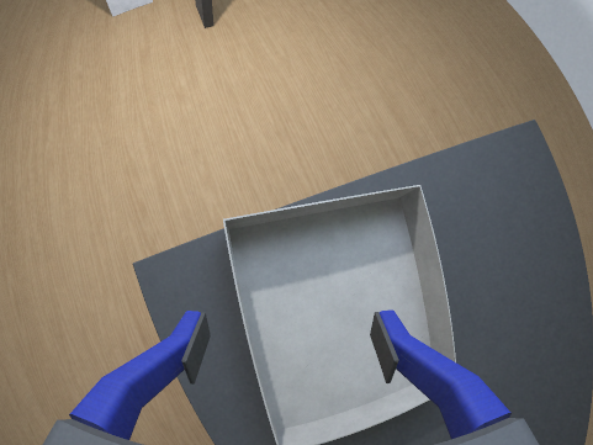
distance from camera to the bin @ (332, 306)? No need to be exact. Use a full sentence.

The scene depth at the bin @ (332, 306) is 0.37 m.

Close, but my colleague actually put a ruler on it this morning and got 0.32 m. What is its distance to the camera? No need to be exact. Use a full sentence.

The scene depth at the bin @ (332, 306) is 0.32 m.

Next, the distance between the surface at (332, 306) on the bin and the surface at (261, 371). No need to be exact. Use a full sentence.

The 3D distance between the surface at (332, 306) on the bin and the surface at (261, 371) comes to 0.11 m.

